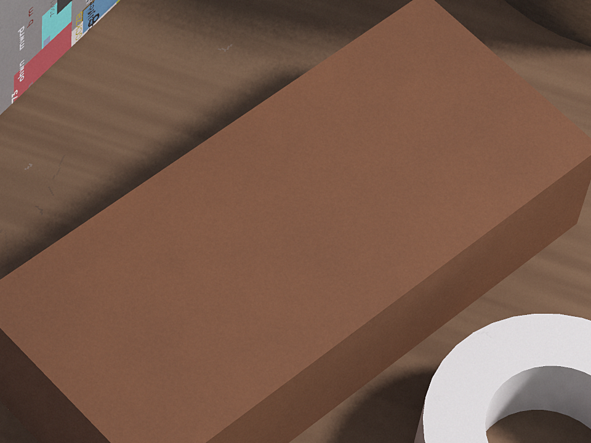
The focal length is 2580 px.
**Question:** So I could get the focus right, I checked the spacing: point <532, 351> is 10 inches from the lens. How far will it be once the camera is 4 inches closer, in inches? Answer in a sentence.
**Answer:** It works out to 6 inches.

